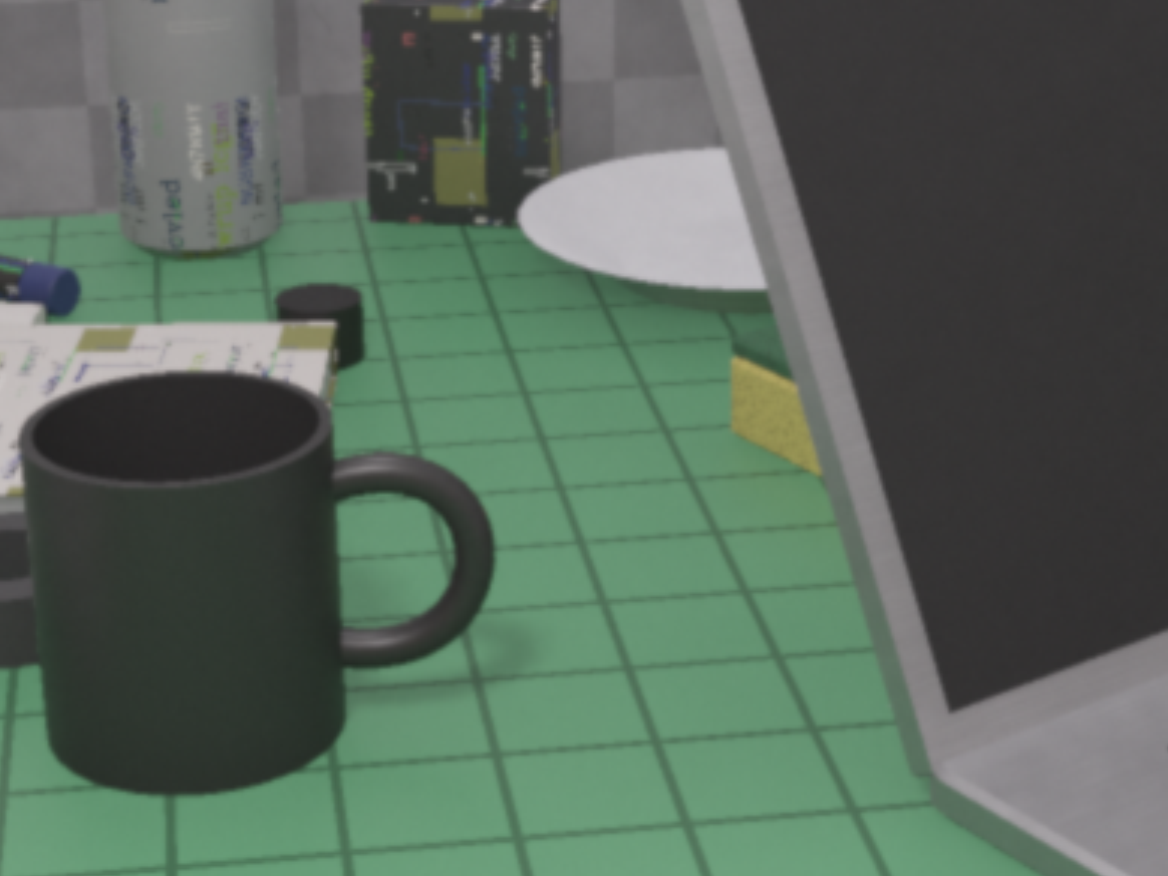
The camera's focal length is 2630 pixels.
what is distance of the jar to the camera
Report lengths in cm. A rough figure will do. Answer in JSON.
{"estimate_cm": 92}

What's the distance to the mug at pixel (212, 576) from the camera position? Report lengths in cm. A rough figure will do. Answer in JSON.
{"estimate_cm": 58}

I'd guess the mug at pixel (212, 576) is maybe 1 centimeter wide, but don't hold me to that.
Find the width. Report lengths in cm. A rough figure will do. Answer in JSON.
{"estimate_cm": 11}

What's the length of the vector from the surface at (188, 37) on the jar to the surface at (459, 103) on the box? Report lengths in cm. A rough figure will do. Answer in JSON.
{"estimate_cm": 11}

